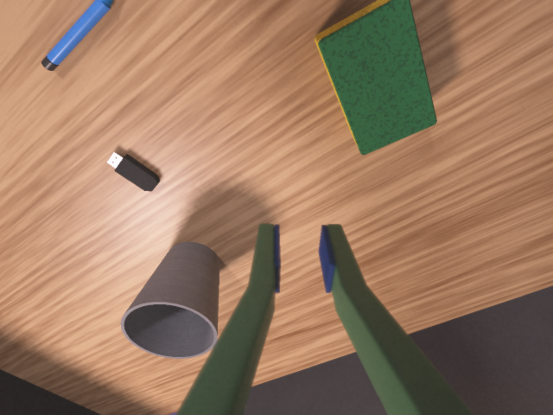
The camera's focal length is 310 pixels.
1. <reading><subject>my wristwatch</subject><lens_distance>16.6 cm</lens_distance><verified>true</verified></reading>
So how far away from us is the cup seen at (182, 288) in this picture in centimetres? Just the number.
28.1
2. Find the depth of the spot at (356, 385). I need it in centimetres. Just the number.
59.2
